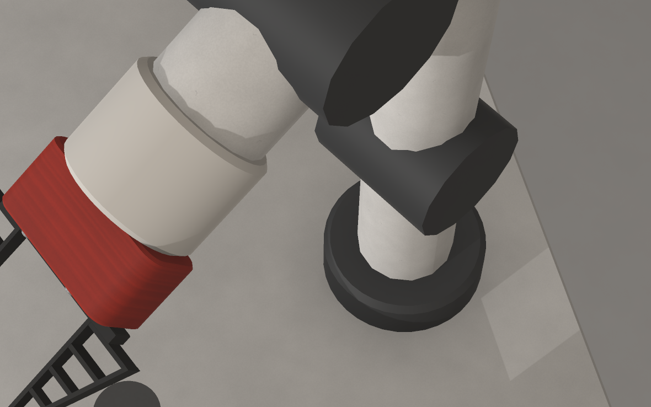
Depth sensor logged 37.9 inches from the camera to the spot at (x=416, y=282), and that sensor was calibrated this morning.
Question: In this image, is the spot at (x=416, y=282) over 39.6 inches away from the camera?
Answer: no

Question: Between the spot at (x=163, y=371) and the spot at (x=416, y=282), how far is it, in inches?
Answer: 5.8 inches

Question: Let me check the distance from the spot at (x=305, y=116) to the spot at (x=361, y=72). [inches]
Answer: 17.1 inches

